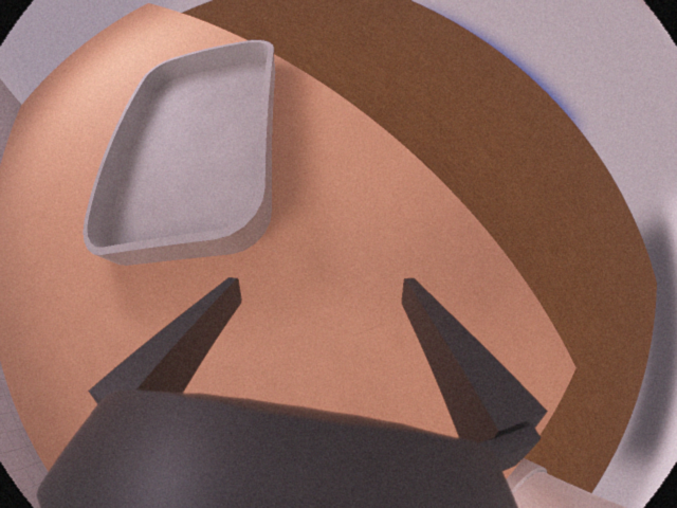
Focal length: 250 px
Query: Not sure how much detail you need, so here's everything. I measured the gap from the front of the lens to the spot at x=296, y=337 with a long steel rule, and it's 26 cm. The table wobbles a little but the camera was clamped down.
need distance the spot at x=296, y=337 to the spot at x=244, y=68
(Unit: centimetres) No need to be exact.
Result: About 49 cm.
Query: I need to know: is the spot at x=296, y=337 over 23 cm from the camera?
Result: Yep.
